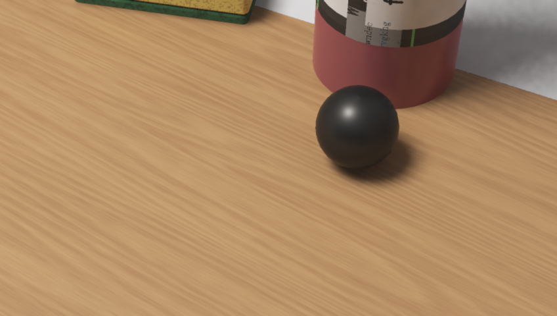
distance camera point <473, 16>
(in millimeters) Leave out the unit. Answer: 639
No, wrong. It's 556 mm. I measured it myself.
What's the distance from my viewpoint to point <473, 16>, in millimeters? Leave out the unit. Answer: 556
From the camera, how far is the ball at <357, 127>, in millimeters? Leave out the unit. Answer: 454
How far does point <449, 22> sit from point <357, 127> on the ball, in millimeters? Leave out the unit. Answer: 68
